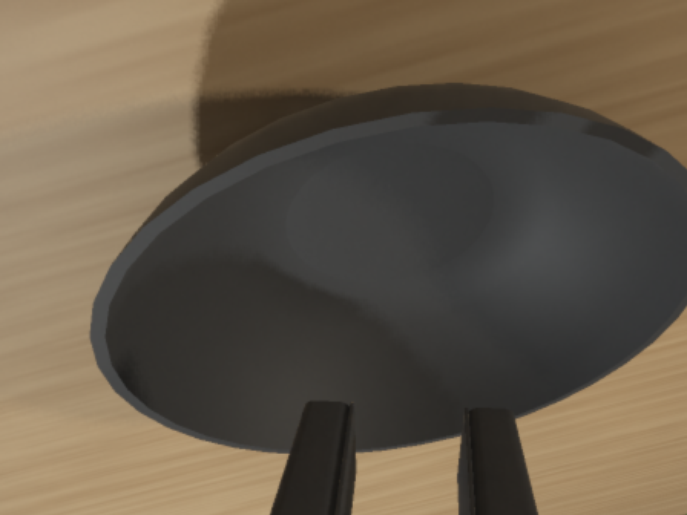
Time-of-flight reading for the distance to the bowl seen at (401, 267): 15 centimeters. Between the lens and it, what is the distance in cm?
15 centimetres
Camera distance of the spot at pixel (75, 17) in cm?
9.5 centimetres
